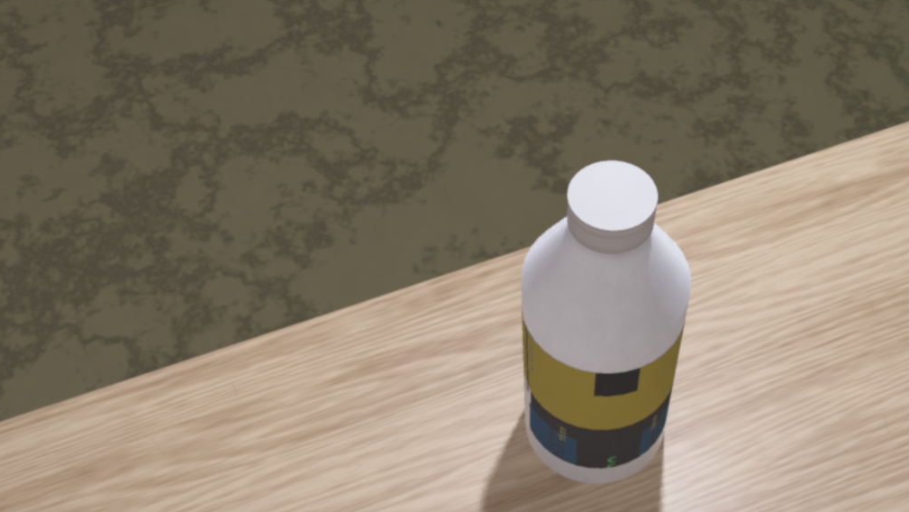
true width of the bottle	60 mm.
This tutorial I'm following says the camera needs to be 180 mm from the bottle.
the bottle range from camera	393 mm.
